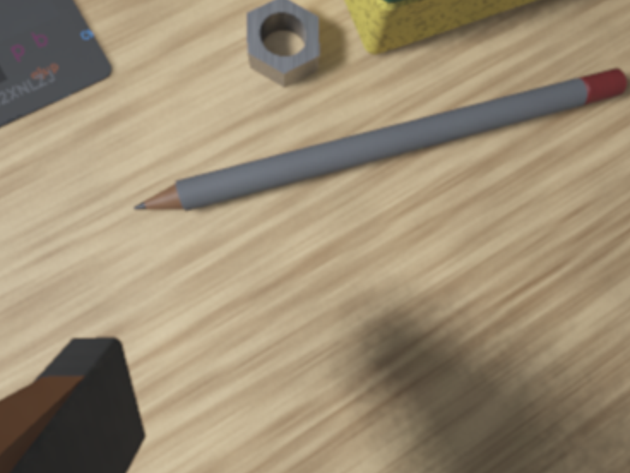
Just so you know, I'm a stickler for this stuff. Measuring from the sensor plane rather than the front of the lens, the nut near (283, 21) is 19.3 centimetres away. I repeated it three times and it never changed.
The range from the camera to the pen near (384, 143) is 18.5 centimetres.
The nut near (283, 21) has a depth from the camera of 19.3 centimetres.
